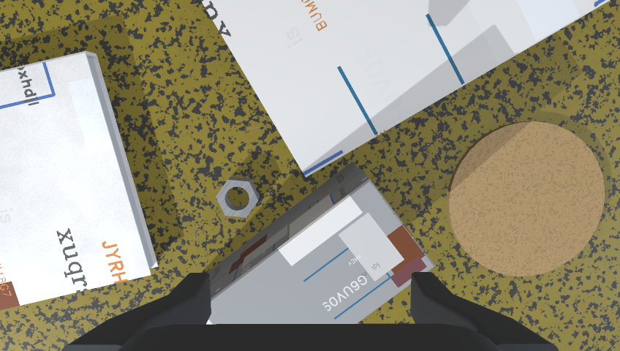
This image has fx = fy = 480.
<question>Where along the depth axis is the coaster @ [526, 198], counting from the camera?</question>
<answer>262 mm</answer>
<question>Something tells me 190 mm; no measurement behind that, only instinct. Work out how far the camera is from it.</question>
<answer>262 mm</answer>
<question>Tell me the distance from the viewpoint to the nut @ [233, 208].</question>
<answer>254 mm</answer>
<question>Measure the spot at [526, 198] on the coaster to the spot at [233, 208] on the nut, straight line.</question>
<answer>159 mm</answer>
